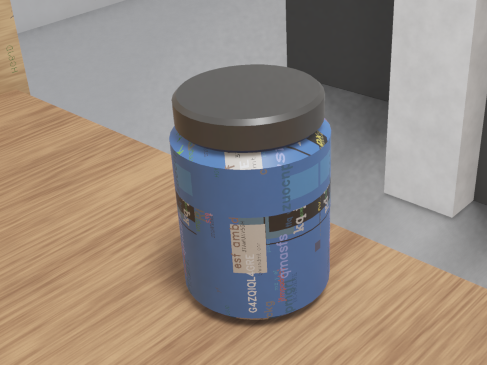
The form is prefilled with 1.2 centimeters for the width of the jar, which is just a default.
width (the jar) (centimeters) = 6.9
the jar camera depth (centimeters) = 28.7
